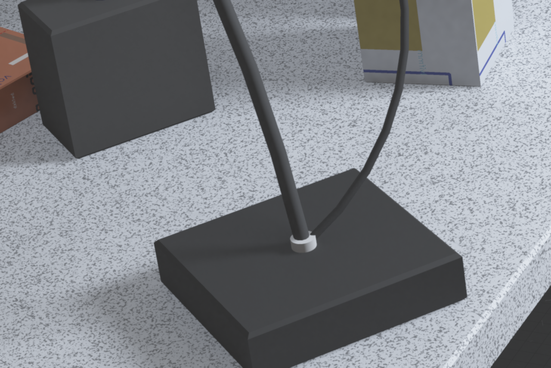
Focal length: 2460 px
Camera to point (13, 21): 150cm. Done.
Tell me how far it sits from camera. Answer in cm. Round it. 150cm
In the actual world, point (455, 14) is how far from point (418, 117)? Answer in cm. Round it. 6cm
